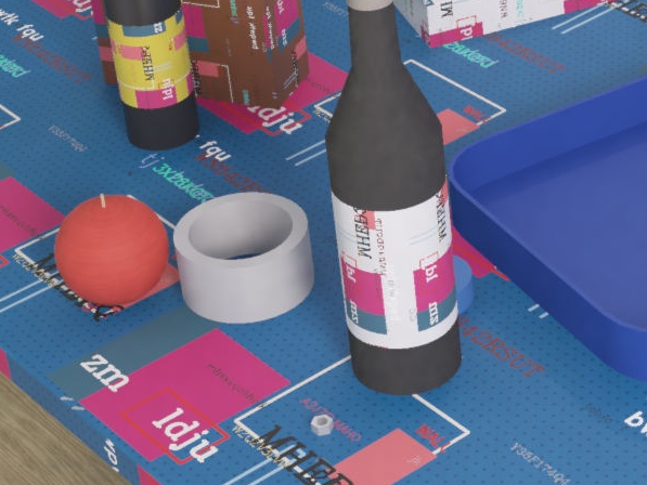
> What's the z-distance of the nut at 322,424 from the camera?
1.47 m.
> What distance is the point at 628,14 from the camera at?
1.89 m.
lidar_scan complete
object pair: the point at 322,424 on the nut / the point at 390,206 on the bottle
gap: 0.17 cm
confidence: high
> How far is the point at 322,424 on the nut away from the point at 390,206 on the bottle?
About 0.17 m, going by the photo. Is 0.17 cm a typo?
